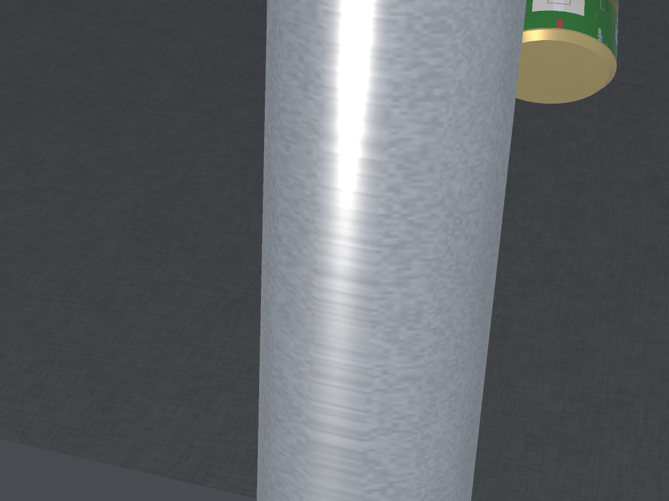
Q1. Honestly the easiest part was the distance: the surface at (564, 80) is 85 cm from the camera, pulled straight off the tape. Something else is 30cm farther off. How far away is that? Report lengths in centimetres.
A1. 115cm.

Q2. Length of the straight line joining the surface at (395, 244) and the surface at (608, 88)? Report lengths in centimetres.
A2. About 269.9cm.

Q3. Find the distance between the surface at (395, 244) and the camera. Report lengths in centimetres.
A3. About 28.4cm.

